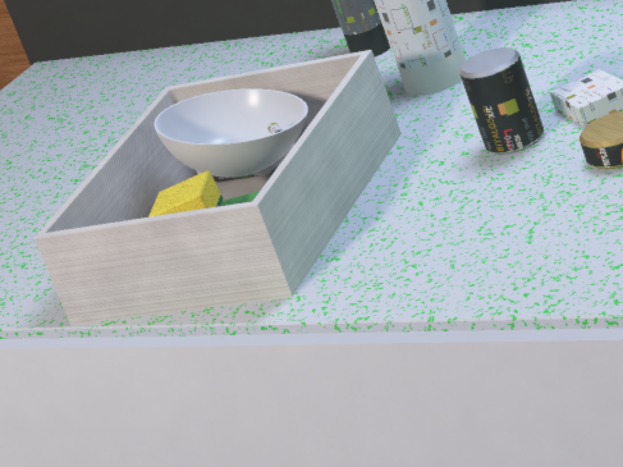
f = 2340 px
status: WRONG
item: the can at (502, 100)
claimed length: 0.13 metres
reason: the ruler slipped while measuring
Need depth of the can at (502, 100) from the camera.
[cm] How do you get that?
Physical span ≈ 12.3 cm
Endpoints: (485, 52), (518, 150)
Span in pixels = √((518 - 485)² + (150 - 52)²) = 103 px
Distance = focal length · physical span / span in pixels = 2340 · 12.3 / 103 = 279.4 cm
